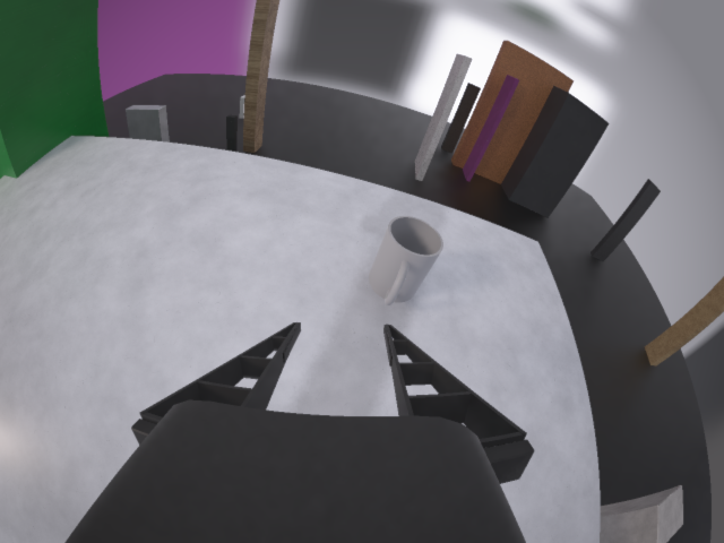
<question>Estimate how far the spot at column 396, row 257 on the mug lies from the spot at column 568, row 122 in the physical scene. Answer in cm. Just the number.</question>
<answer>274.1</answer>
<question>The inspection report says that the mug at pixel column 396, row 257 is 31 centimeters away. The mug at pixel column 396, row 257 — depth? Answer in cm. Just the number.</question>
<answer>31</answer>
